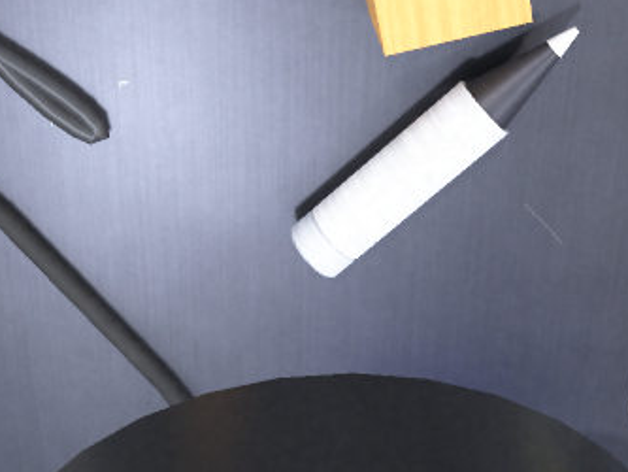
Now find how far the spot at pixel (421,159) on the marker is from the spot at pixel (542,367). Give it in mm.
91

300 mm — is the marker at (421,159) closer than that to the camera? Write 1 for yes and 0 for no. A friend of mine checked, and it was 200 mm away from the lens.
1

